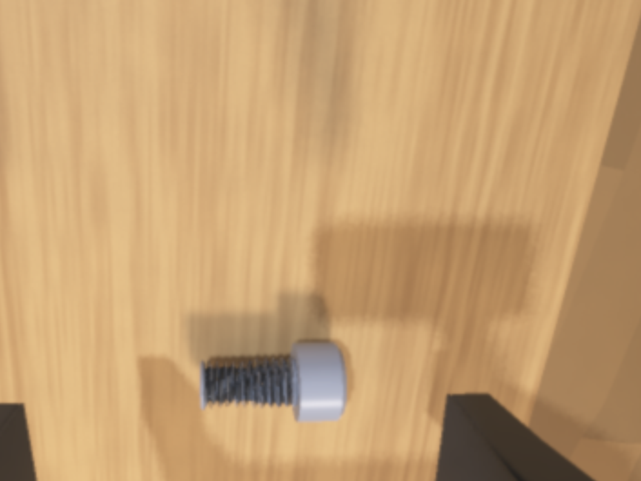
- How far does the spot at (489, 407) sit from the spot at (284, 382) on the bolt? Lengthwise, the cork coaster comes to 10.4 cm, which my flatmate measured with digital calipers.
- 7.2 cm
